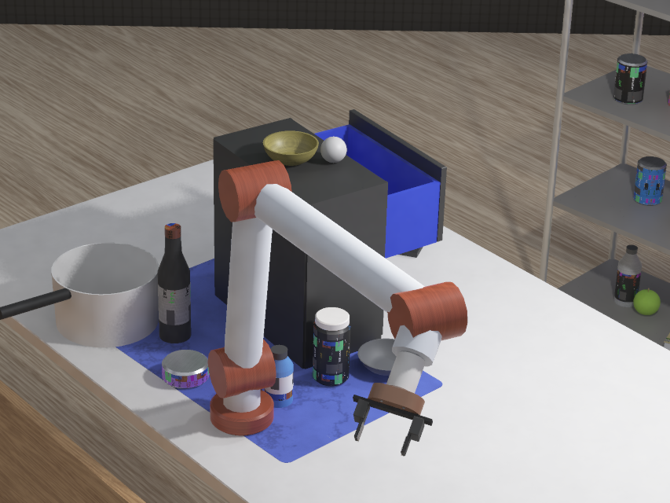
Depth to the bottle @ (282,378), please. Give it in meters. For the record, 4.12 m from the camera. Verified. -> Depth: 4.12 m.
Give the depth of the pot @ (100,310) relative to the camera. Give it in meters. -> It's 4.32 m away.
